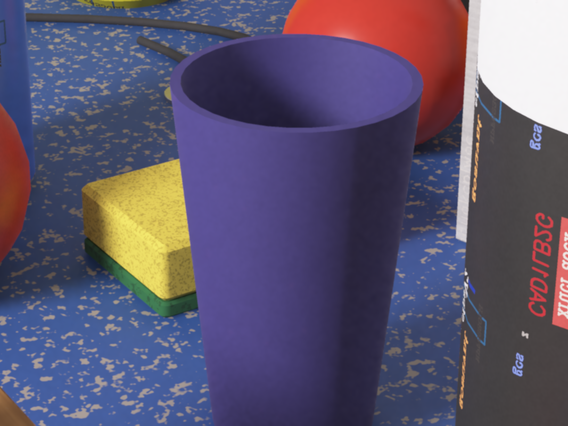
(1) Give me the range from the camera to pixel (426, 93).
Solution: 678 mm
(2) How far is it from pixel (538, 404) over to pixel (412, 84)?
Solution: 132 mm
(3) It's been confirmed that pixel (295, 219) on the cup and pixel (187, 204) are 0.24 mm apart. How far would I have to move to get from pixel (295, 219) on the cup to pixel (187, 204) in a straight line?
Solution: I think there's been a mix-up: it looks like 39 mm, not 0.24 mm.
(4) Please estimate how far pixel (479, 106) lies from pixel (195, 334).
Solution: 222 mm
